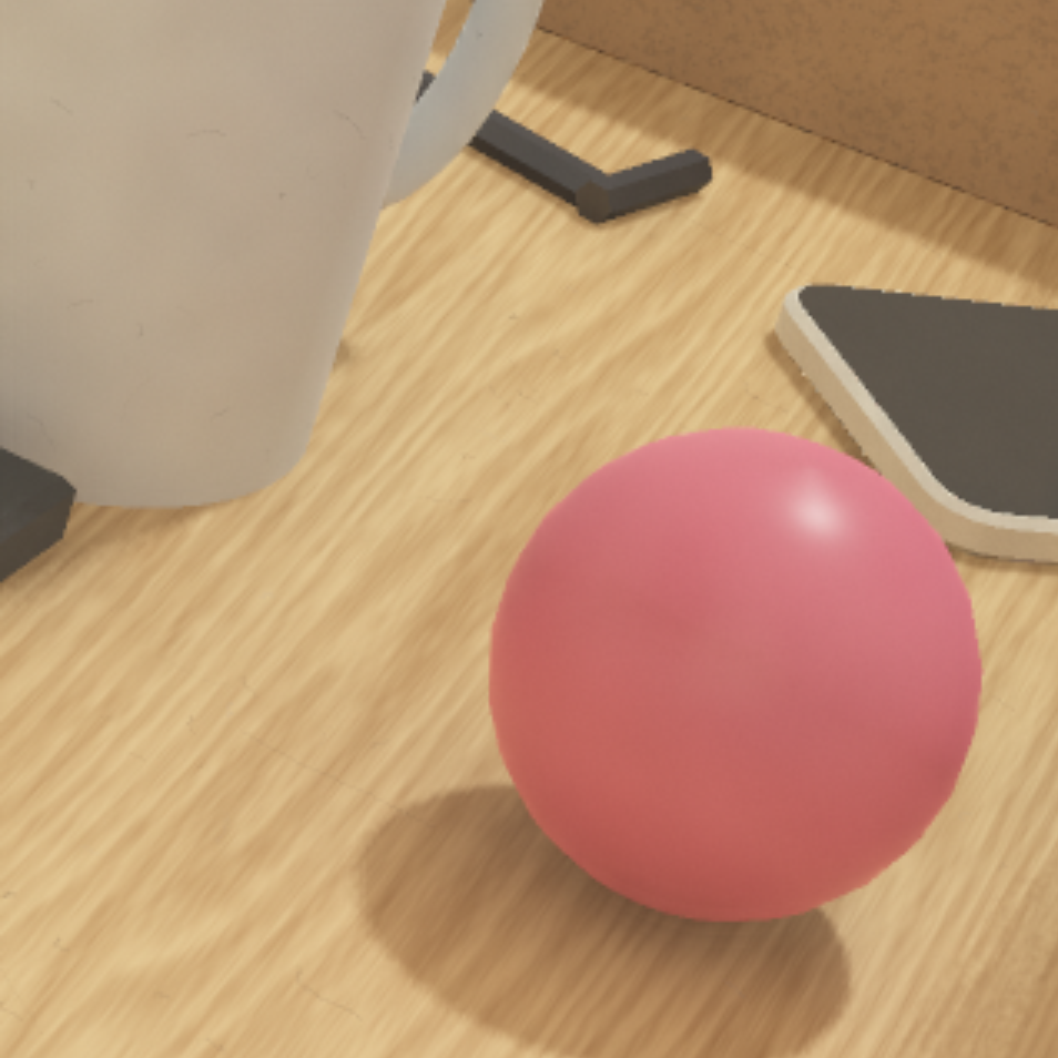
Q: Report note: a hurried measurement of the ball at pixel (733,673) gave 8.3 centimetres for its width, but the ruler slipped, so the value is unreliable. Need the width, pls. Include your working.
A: Distance ≈ 88.8 cm
Endpoints: (561, 847), (907, 501)
Apparent size = √((907 - 561)² + (847 - 501)²) = 489 px
Focal length ≈ 6660 px
Physical size = distance · apparent size / focal length = 88.8 · 489 / 6660 = 6.5 cm
